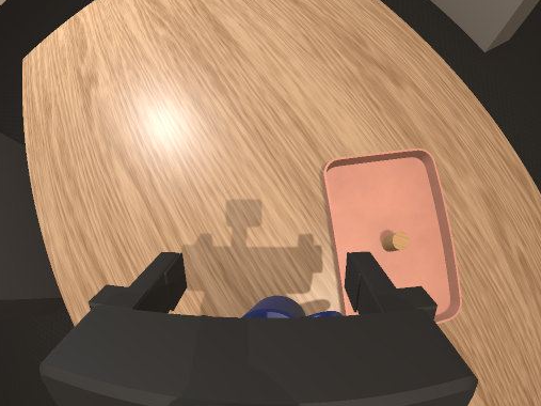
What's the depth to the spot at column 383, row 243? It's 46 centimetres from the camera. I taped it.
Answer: 46 centimetres
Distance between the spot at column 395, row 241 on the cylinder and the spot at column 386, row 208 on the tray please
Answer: 8.6 centimetres
